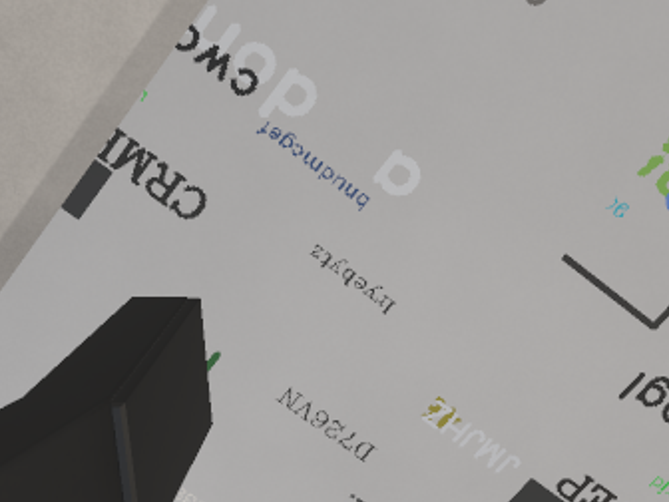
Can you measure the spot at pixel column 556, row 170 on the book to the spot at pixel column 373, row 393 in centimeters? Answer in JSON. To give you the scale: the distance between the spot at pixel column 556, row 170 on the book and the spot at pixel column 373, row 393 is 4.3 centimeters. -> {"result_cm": 4.3}
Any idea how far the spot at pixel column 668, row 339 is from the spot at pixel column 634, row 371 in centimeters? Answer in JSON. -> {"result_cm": 0.7}
